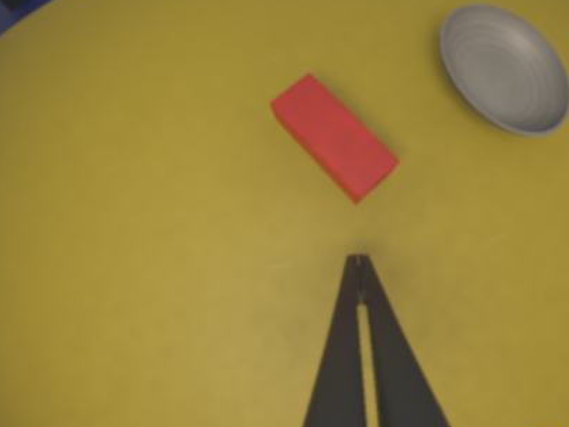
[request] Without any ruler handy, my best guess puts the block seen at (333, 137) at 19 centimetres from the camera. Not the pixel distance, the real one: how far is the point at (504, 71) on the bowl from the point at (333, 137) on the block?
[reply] Around 17.3 centimetres.
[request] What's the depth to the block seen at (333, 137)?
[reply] Around 17.7 centimetres.
